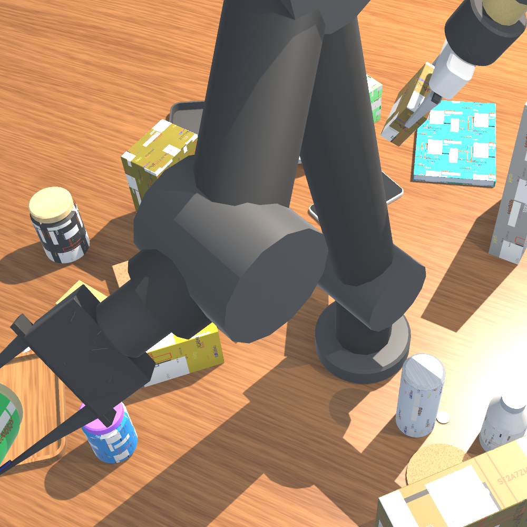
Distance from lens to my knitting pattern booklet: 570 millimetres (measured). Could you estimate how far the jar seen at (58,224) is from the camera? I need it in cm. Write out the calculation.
Actual size ≈ 7.0 cm
Edges: (37, 233), (80, 216)
Size in the image = √((80 − 37)² + (233 − 216)²) = 46 px
Focal length ≈ 790 px
Depth = focal length × actual size / size in the image = 790 × 7.0 / 46 = 120.2 cm
